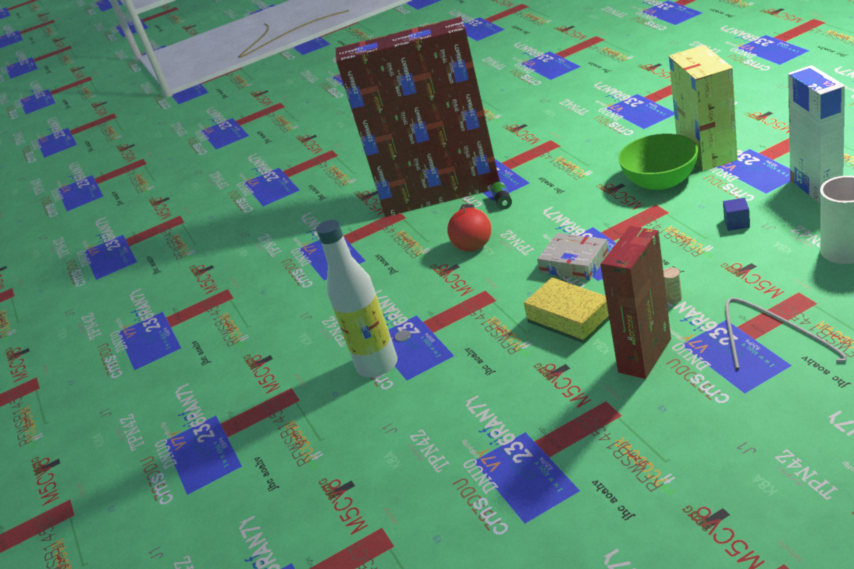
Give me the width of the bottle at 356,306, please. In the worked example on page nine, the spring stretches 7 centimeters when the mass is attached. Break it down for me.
Depth: about 128.9 cm
Edge pixels: (332, 305), (374, 290)
Apparent size = sqrt((374 - 332)^2 + (305 - 290)^2) = 45 px
Focal length: about 980 px
True size = depth * apparent size / focal length = 128.9 * 45 / 980 = 5.9 cm
